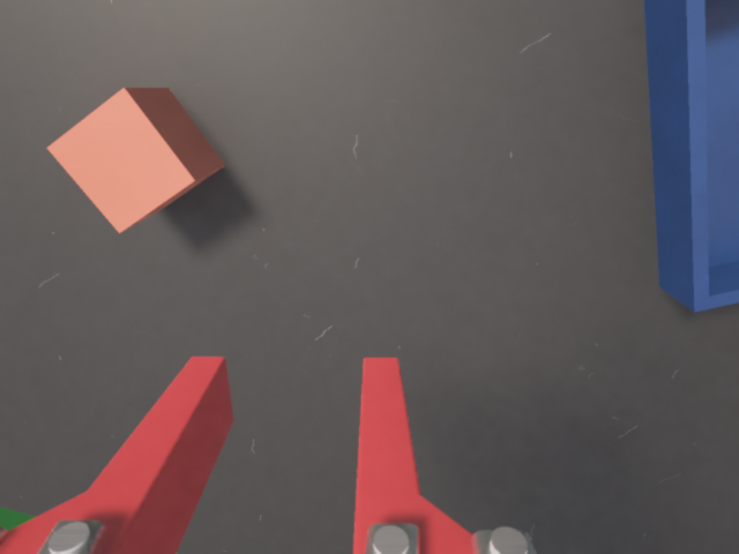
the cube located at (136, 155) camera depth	202 mm
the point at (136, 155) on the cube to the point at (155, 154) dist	8 mm
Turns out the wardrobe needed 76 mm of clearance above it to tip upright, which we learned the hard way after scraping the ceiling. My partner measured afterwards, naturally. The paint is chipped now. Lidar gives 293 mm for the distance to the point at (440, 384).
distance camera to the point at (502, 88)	231 mm
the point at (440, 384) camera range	293 mm
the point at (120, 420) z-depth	307 mm
